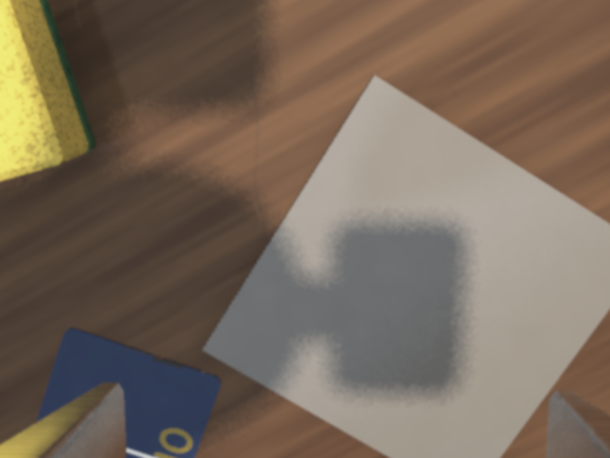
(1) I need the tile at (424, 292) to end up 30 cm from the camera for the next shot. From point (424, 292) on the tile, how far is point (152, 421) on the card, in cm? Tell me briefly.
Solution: About 10 cm, straight-line.
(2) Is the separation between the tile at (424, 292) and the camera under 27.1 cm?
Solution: yes
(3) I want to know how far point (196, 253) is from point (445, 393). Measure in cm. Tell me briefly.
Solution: Roughly 9.3 cm in a straight line.
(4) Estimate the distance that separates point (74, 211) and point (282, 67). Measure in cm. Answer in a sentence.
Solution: It's about 8 cm.
